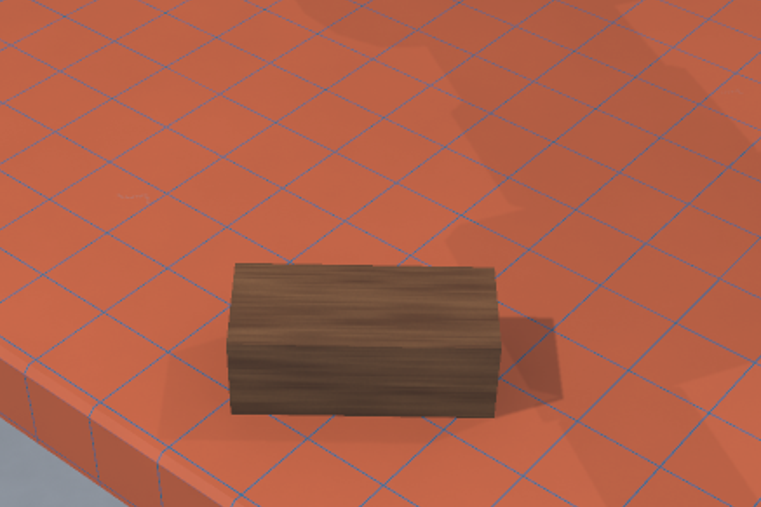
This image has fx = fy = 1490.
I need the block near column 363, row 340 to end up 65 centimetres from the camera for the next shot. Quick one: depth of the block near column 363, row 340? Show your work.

Physical span ≈ 3.8 cm
Edges: (362, 416), (365, 266)
Span in the image = √((365 - 362)² + (416 - 266)²) = 150 px
Depth = focal length · physical span / span in the image = 1490 · 3.8 / 150 = 37.7 cm
